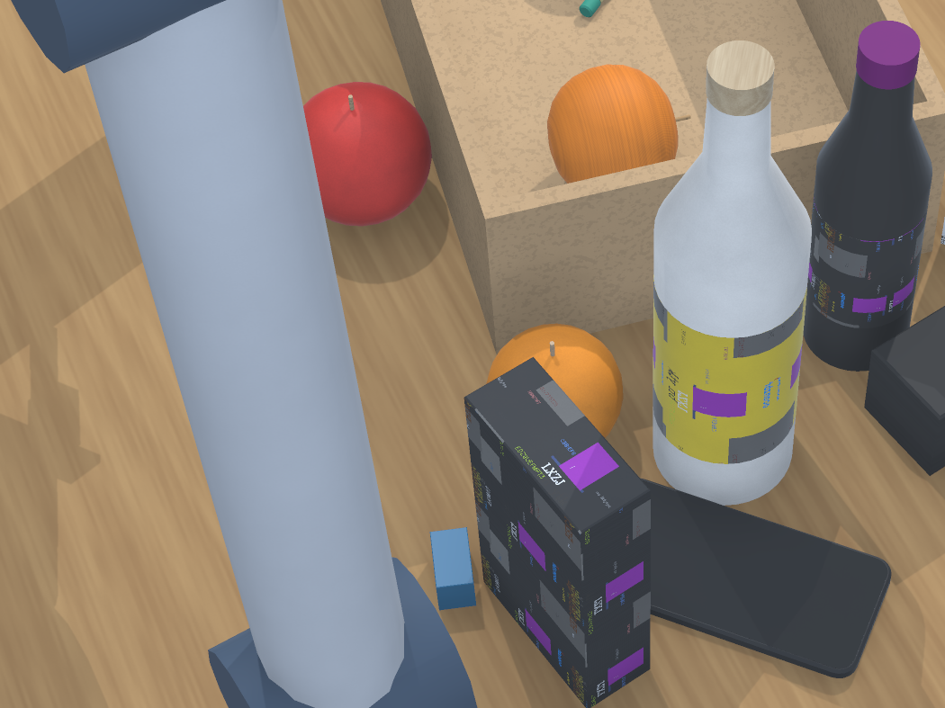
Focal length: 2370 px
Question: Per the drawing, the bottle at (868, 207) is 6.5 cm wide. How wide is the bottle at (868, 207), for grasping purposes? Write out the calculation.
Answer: True size ≈ 6.5 cm (your figure)
Answer: 6.5 cm
